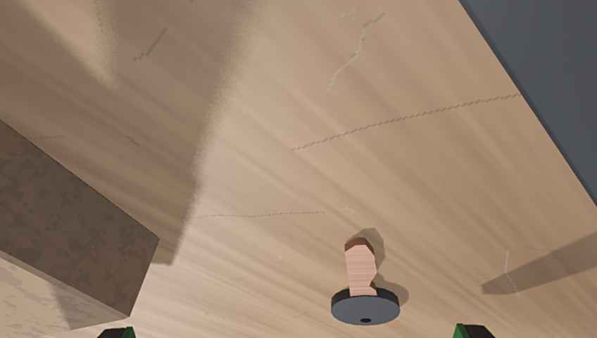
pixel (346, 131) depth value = 70 millimetres.
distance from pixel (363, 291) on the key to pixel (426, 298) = 24 millimetres.
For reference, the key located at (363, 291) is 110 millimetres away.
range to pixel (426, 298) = 118 millimetres.
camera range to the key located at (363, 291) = 110 millimetres.
